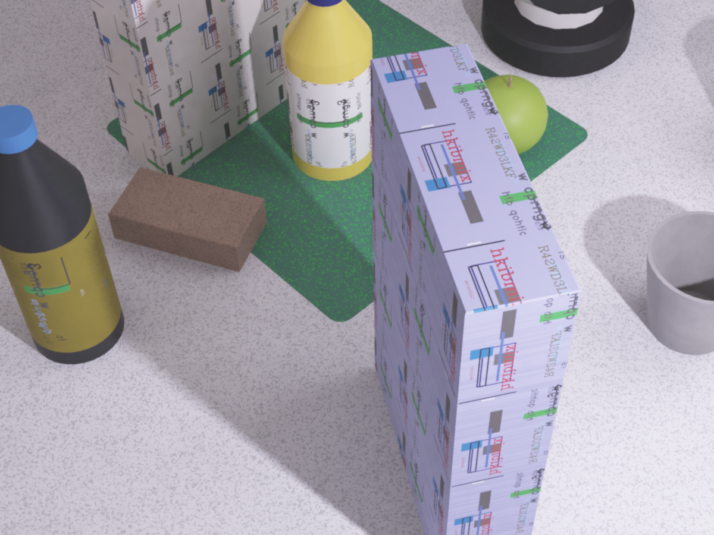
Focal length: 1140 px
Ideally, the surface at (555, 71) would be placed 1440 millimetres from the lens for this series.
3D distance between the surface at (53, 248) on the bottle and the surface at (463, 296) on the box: 340 millimetres
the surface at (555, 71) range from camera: 1014 millimetres
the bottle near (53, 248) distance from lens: 738 millimetres
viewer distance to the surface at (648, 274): 799 millimetres
